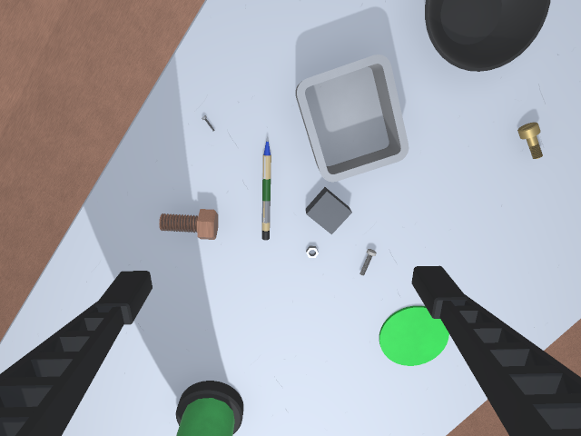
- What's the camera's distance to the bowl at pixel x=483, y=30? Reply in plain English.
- Maybe 362 millimeters.
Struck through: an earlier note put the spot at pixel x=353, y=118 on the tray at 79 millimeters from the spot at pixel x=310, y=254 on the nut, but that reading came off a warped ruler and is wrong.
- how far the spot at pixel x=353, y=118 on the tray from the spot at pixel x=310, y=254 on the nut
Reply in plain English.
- Just about 162 millimeters.
